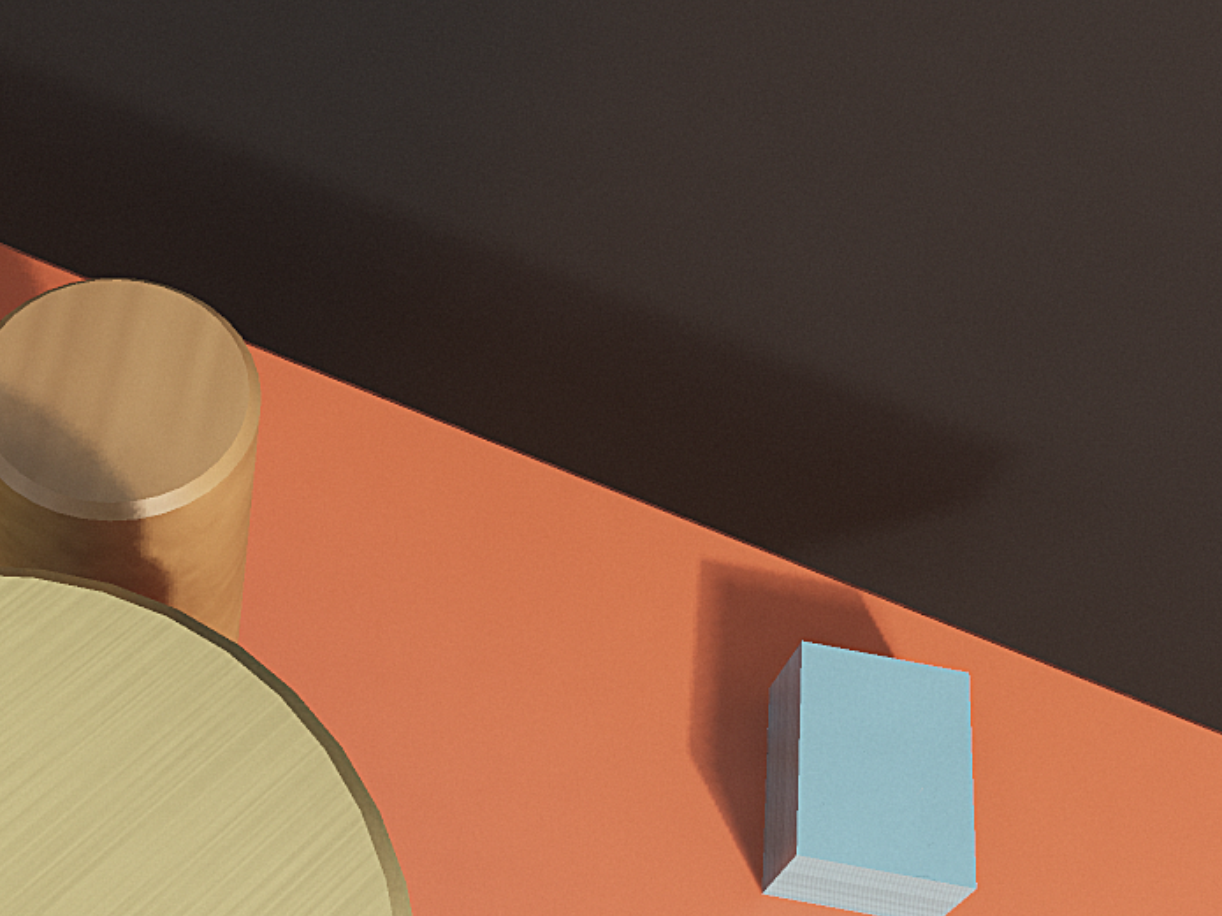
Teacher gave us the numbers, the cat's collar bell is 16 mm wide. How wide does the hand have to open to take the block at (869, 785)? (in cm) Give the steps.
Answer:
Distance ≈ 27.2 cm
Edge pixels: (767, 780), (971, 787)
Apparent size = √((971 − 767)² + (787 − 780)²) = 204 px
Focal length ≈ 1770 px
Physical size = distance × apparent size ÷ focal length = 27.2 × 204 ÷ 1770 = 3.1 cm
